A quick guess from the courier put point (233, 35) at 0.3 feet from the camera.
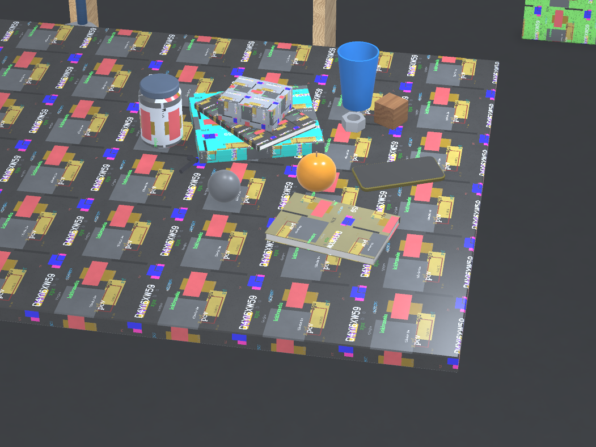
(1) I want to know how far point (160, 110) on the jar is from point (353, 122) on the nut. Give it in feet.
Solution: 1.2
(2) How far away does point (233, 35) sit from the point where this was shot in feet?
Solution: 16.9
